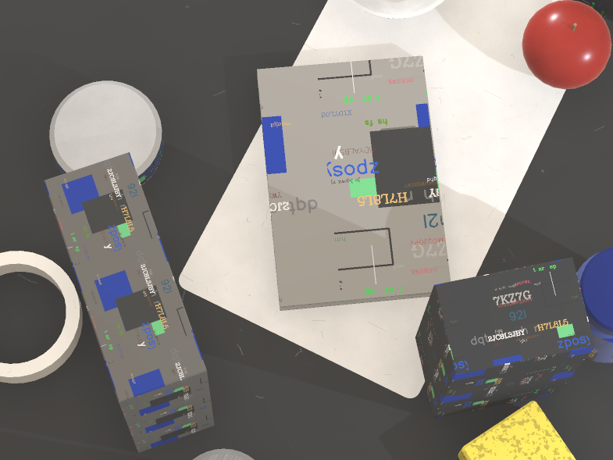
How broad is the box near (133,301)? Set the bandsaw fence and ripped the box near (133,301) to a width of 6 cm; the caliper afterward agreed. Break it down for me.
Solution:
Real size = 6.0 cm (from the question)
So the width is 6.0 cm.
